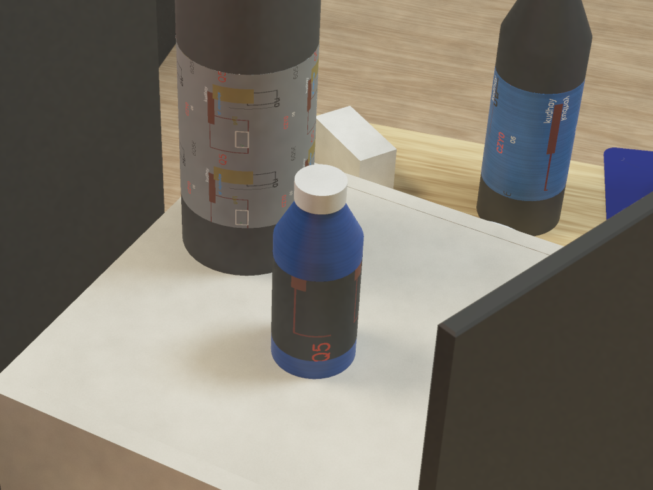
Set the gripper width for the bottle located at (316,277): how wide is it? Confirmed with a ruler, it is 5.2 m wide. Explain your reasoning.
5.2 m can't be right, so I'll go by the picture.
Distance from the camera ~ 82.4 cm
Opposite edges: (272, 270), (361, 273)
Apparent span = sqrt((361 - 272)**2 + (273 - 270)**2) = 89 px
Focal length ~ 1410 px
Actual span = distance from the camera * apparent span / focal length = 82.4 * 89 / 1410 = 5.2 cm
